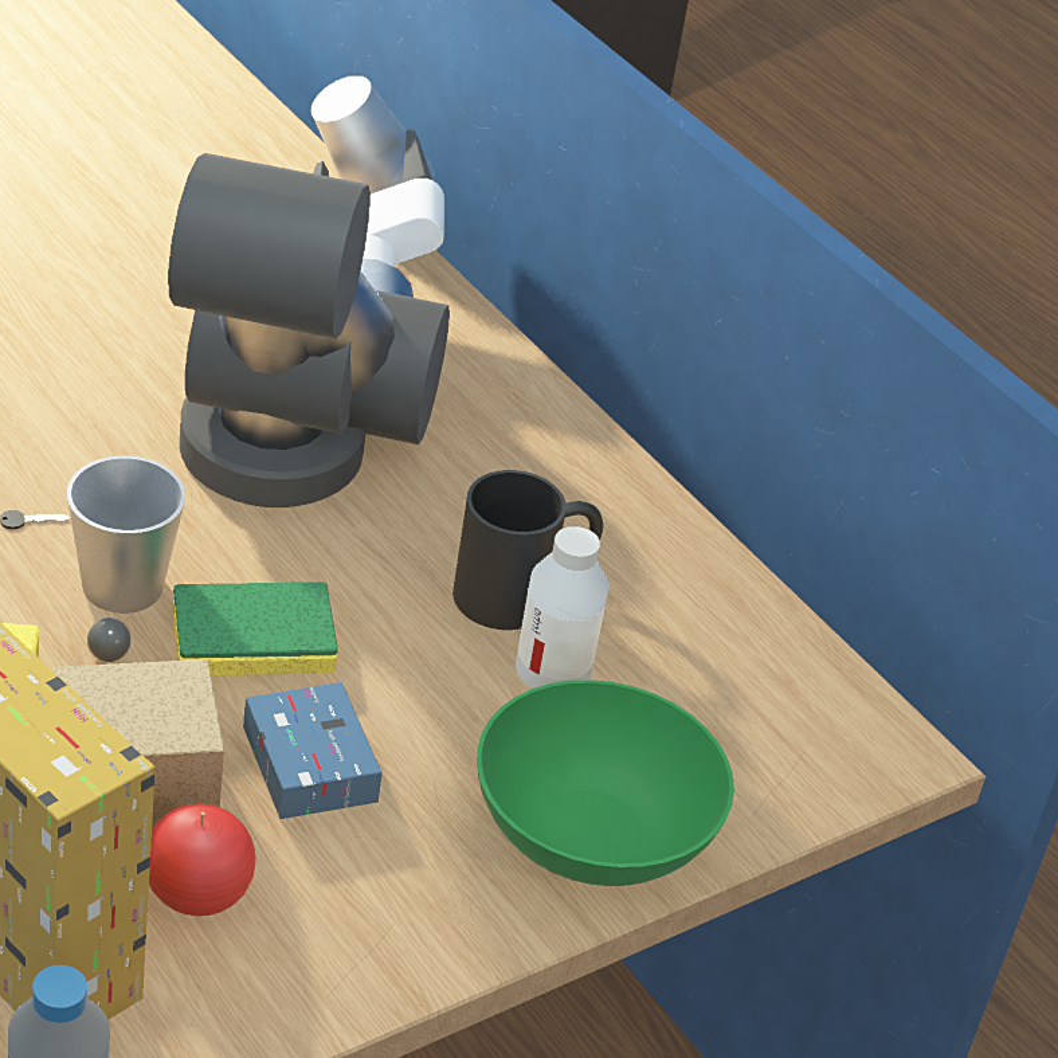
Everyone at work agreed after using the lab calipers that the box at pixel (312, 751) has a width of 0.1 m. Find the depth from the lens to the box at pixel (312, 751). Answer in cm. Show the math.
True size = 10.0 cm, as given
Edge pixels: (257, 759), (367, 740)
Size in pixels = √((367 − 257)² + (759 − 740)²) = 112 px
Focal length ≈ 2670 px
Depth = focal length × true size ÷ size in pixels = 2670 × 10.0 ÷ 112 = 238.4 cm
